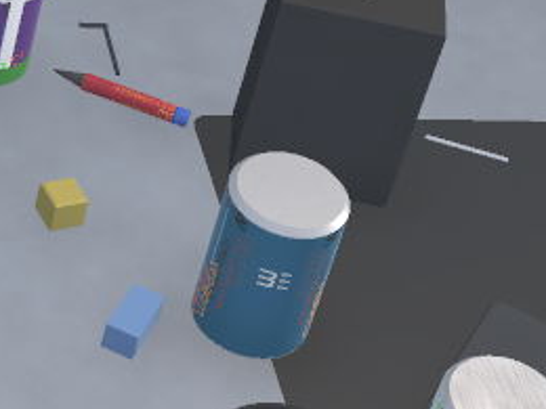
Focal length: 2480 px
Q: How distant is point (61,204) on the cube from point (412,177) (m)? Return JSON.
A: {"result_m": 0.26}
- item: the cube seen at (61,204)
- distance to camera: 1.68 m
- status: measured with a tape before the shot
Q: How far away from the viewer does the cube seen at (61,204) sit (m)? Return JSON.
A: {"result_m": 1.68}
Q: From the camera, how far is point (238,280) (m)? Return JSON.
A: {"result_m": 1.6}
